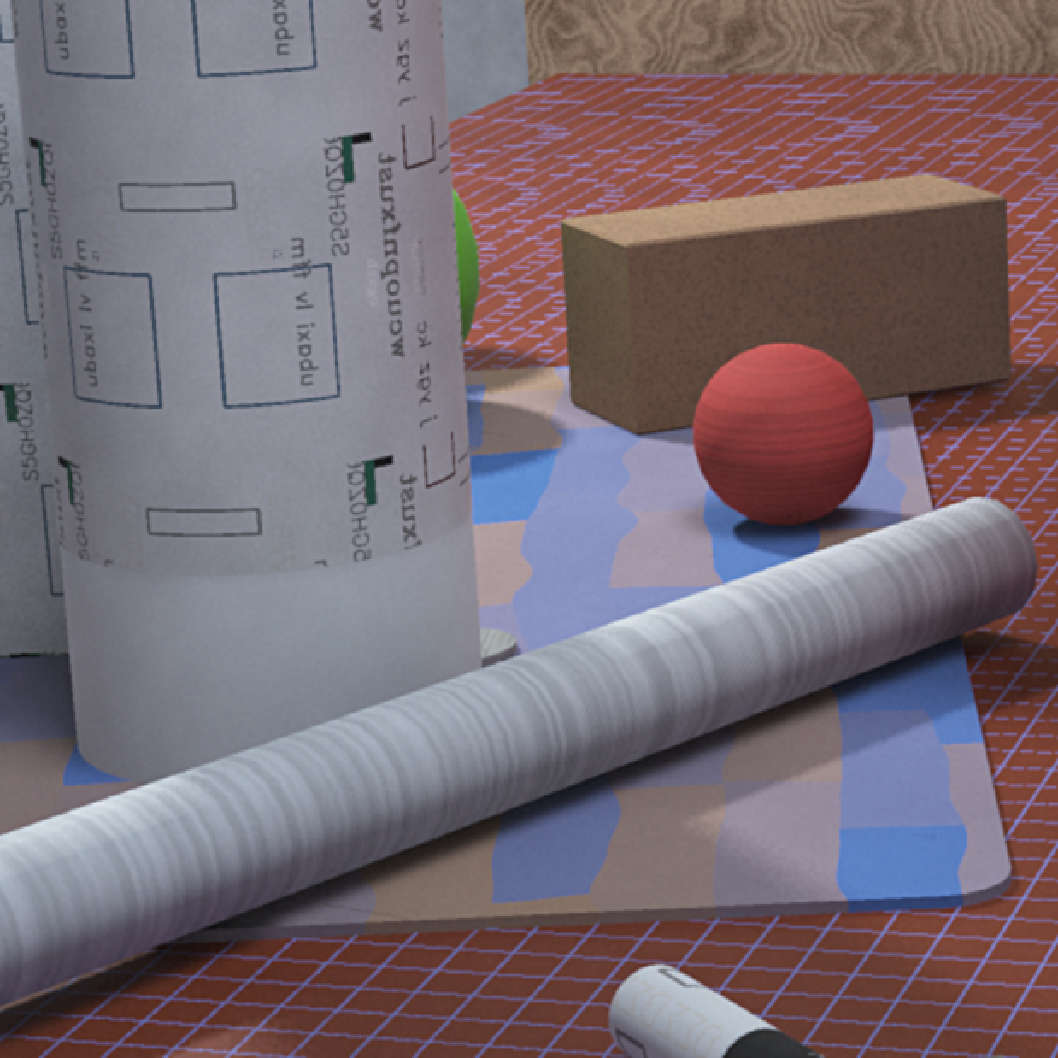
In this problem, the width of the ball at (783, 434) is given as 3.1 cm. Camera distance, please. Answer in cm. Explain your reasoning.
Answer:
Actual size = 3.1 cm (given)
Endpoints: (693, 434), (872, 434)
Size in the image = 872 - 693 = 179 px
Focal length ≈ 3940 px
Distance = focal length · actual size / size in the image = 3940 · 3.1 / 179 = 68.2 cm
